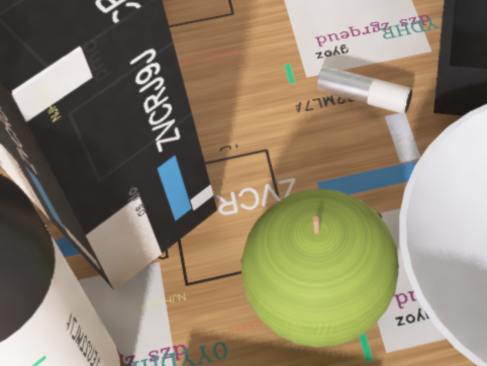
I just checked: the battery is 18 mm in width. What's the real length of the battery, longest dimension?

69 mm

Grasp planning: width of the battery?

18 mm

